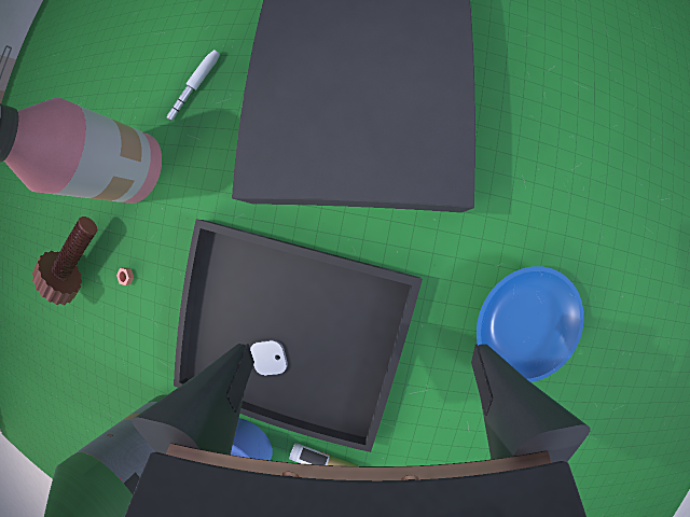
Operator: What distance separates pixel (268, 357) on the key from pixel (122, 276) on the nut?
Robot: Approx. 14.2 centimetres.
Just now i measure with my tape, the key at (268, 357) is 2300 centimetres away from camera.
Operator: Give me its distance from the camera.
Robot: About 22.6 centimetres, going by the photo. Is 2300 centimetres a typo?
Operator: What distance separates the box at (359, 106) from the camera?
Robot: Approx. 18.1 centimetres.
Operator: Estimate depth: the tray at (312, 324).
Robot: Approx. 22.5 centimetres.
